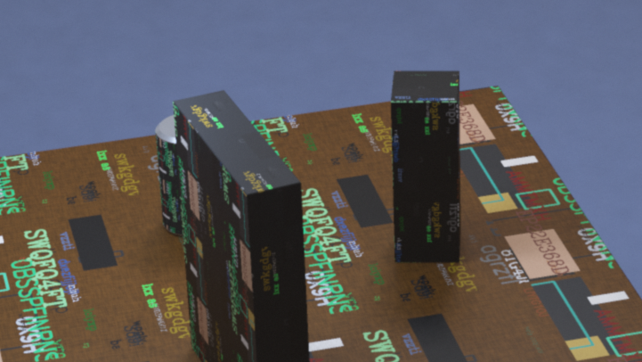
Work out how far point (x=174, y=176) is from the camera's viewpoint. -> around 2.61 metres
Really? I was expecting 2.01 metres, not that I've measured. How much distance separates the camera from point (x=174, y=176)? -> around 2.61 metres
